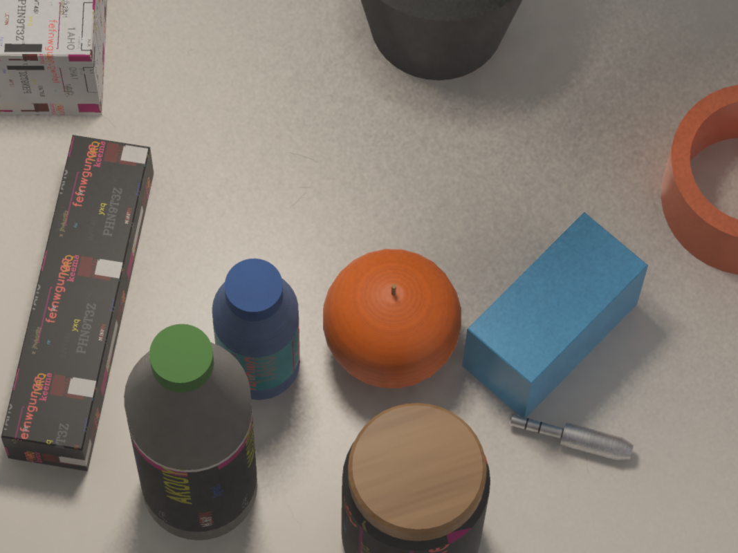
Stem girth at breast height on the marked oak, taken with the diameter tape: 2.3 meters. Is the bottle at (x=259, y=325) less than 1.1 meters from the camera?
no
